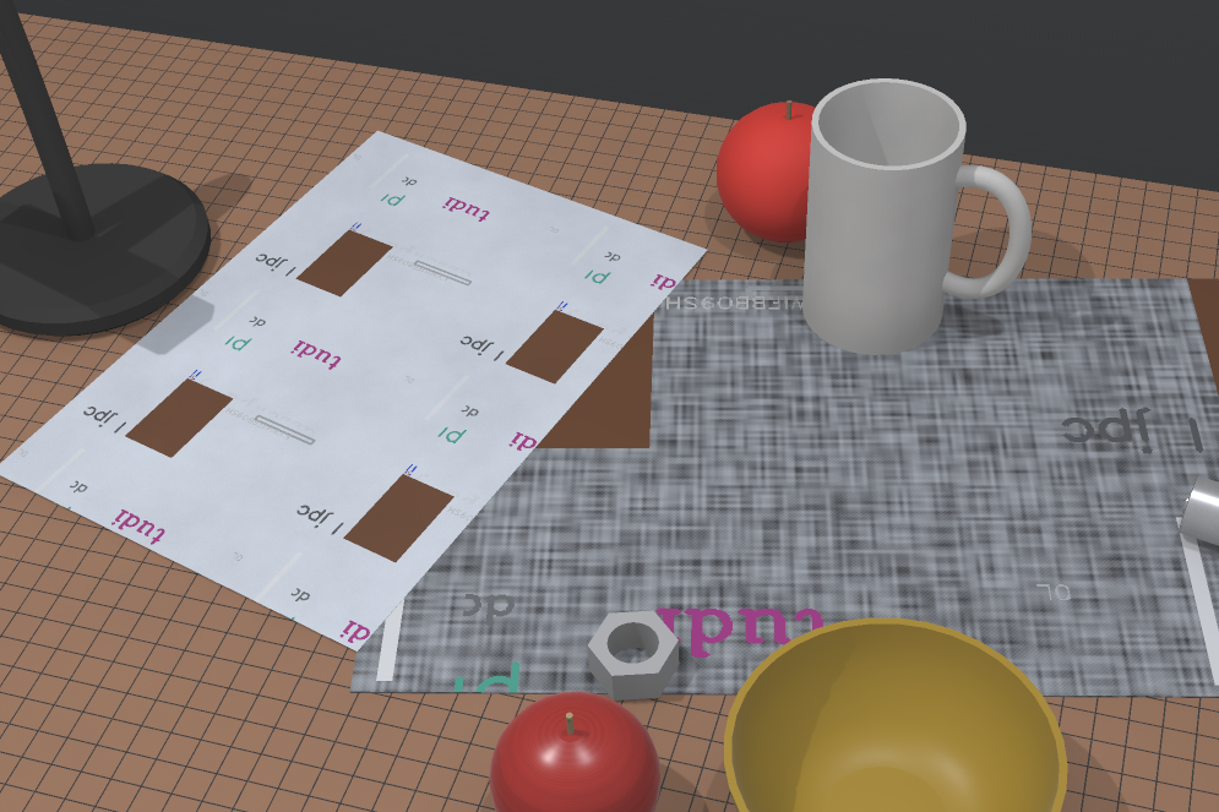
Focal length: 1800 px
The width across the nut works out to 3.6 cm.
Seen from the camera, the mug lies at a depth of 80.4 cm.
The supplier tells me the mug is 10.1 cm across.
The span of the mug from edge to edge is 10.1 cm.
